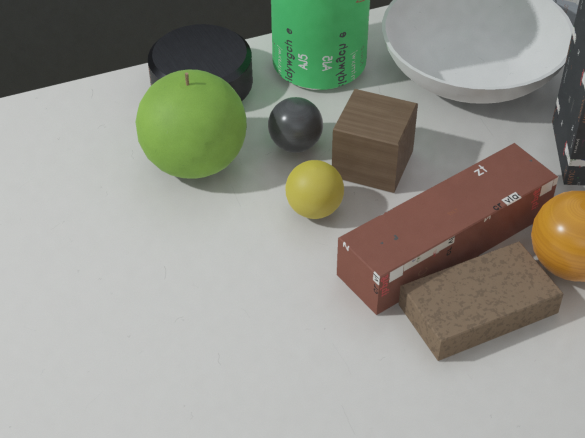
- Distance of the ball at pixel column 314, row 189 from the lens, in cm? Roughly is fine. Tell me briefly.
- Around 76 cm.
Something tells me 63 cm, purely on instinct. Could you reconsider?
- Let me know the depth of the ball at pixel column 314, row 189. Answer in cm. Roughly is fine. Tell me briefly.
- Somewhere near 76 cm.
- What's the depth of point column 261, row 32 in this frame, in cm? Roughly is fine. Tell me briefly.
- Roughly 140 cm.
